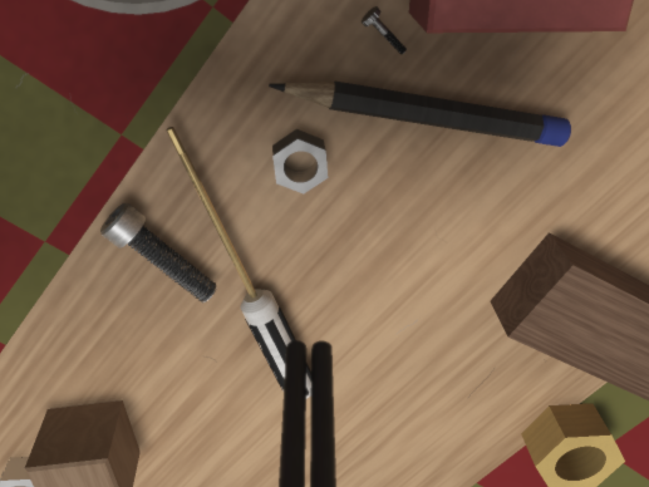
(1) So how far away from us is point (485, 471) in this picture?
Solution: Roughly 34.7 cm.
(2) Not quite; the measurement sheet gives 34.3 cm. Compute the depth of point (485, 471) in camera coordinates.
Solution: 34.3 cm.
